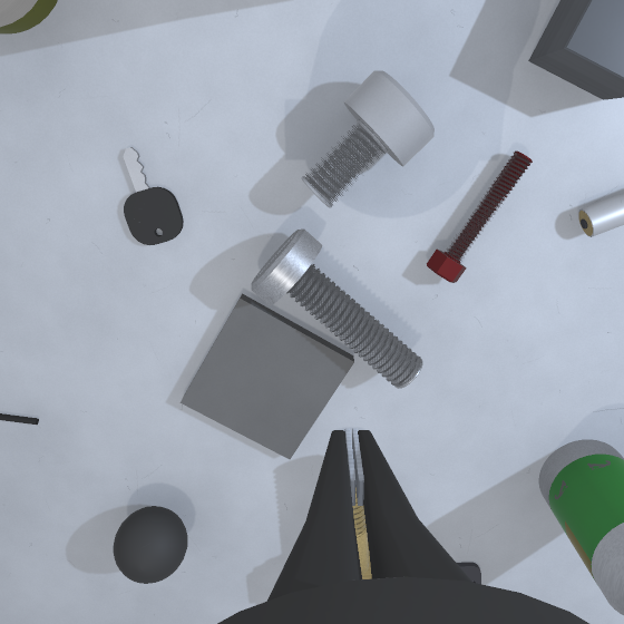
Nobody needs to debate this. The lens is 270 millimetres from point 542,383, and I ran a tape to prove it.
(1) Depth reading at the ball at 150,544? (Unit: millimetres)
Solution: 264 millimetres
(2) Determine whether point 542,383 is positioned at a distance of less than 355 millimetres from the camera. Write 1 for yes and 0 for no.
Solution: 1
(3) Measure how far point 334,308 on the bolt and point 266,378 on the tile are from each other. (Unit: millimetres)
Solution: 53 millimetres
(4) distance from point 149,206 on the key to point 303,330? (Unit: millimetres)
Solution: 88 millimetres
